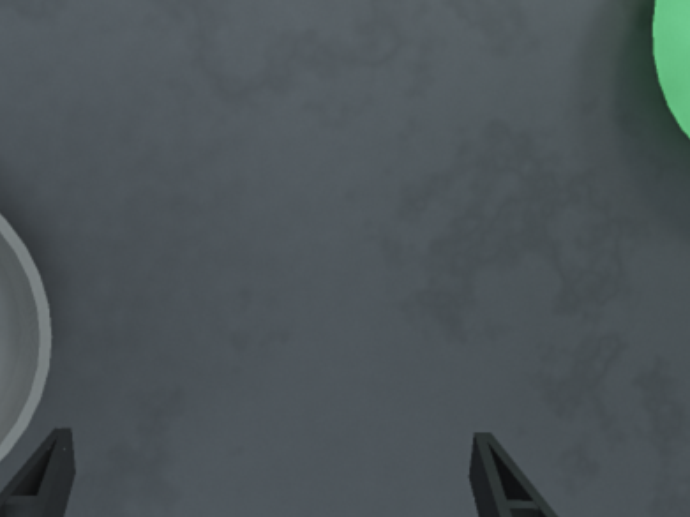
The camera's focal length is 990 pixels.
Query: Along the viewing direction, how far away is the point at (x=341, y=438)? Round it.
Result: The depth is 31 centimeters.
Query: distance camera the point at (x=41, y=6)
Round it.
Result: The depth is 27 centimeters.
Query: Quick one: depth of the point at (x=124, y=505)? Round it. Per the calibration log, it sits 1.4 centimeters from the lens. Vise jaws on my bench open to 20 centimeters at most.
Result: 1.4 centimeters can't be right. It looks like about 30 centimeters.
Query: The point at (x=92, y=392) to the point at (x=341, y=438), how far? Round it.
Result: The distance is about 8 centimeters.
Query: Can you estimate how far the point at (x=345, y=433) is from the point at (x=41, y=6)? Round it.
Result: Looks like 16 centimeters.
